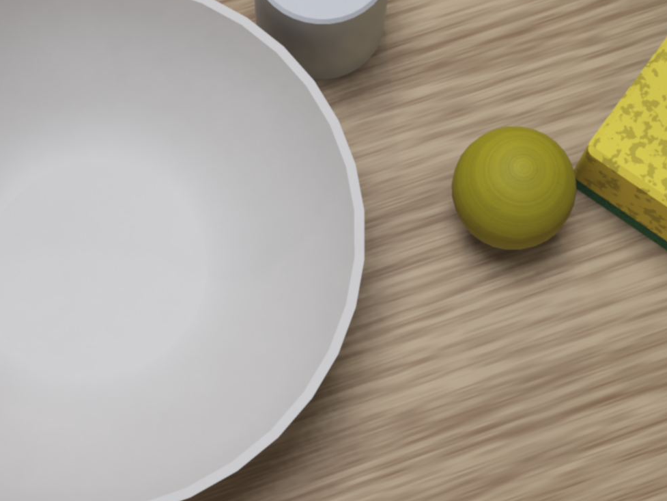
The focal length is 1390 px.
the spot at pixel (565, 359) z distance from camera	18.2 inches.
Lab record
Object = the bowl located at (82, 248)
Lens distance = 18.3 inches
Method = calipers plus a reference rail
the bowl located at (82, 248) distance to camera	18.3 inches.
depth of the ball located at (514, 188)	17.2 inches.
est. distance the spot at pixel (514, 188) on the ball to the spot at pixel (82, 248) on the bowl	5.7 inches.
